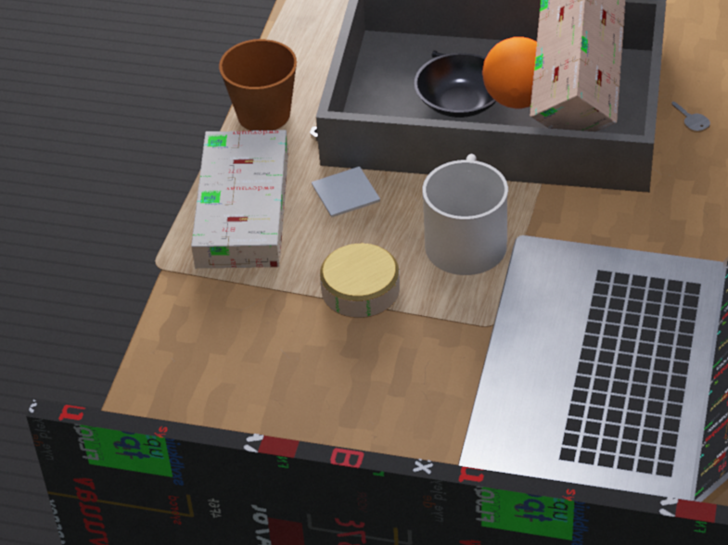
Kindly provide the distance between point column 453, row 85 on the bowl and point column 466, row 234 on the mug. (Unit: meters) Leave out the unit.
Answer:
0.31
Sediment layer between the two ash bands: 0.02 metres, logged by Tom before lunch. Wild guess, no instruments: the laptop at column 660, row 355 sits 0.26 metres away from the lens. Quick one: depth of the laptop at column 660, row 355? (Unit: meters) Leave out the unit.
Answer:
1.89
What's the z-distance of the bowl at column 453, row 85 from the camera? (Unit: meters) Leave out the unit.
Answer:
2.21
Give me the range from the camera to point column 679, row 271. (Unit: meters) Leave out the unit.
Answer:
1.97
